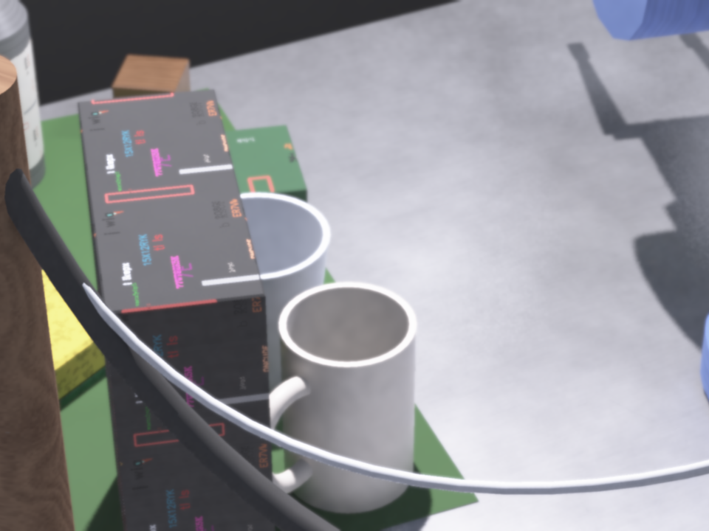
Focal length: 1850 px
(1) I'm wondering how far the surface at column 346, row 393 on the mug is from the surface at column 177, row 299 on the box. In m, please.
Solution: 0.193 metres
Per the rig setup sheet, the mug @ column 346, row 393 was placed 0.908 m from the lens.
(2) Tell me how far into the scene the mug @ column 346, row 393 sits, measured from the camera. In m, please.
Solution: 0.908 metres
